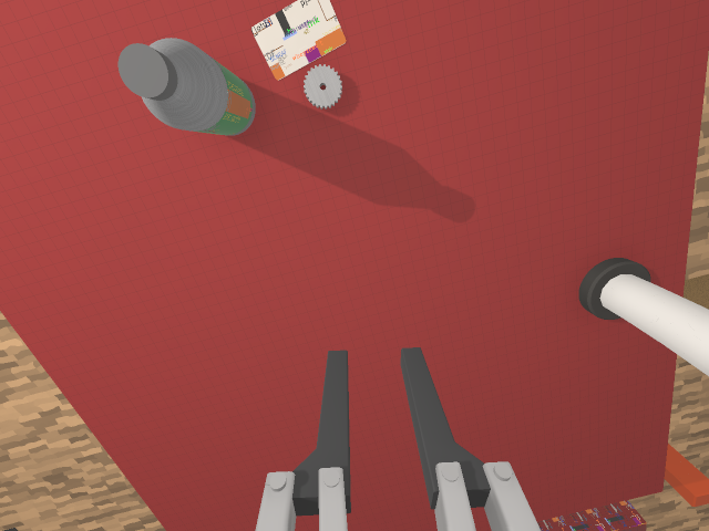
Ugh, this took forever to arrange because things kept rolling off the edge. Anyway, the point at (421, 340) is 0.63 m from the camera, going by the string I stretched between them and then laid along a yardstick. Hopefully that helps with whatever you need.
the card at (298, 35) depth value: 0.446 m
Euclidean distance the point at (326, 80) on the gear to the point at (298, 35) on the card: 0.07 m
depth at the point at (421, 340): 0.63 m
